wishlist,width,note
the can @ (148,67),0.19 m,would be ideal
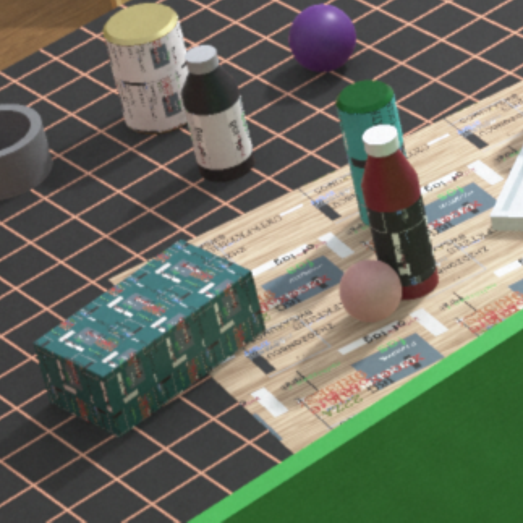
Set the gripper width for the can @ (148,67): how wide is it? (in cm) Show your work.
Distance from the camera ~ 335.3 cm
Endpoints: (115, 77), (184, 60)
Apparent span = sqrt((184 - 115)**2 + (77 - 60)**2) = 71 px
Focal length ~ 3470 px
Real span = distance from the camera * apparent span / focal length = 335.3 * 71 / 3470 = 6.9 cm
